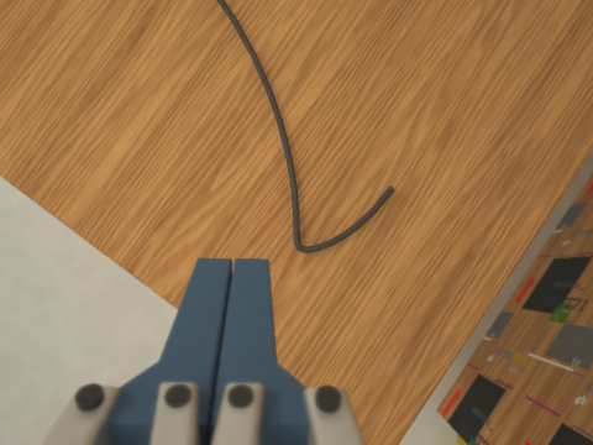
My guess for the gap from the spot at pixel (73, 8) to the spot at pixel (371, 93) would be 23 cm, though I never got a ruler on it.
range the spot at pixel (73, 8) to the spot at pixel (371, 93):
25 cm
